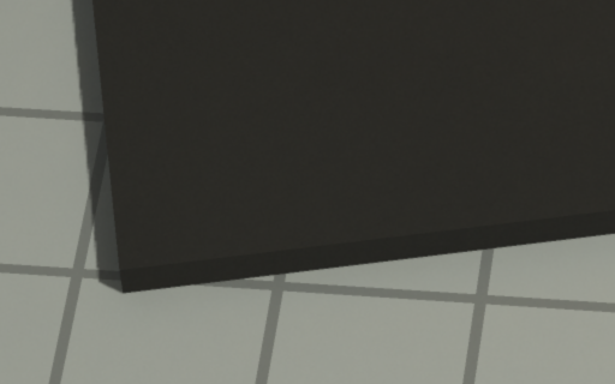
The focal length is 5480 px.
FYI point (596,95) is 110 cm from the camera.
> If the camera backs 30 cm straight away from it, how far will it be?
140 cm.
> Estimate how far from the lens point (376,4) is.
111.9 cm.
